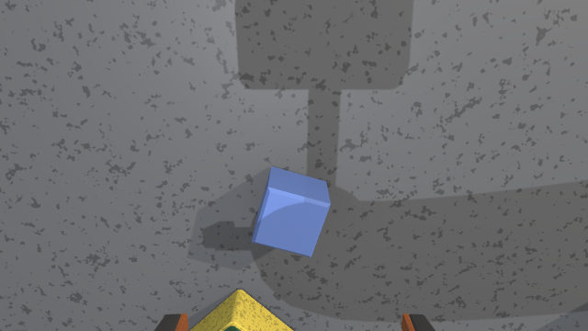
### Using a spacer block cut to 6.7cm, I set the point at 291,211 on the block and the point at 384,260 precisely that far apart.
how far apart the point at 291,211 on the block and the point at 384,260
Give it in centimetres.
6.7cm.

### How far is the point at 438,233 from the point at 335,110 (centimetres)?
Around 8cm.

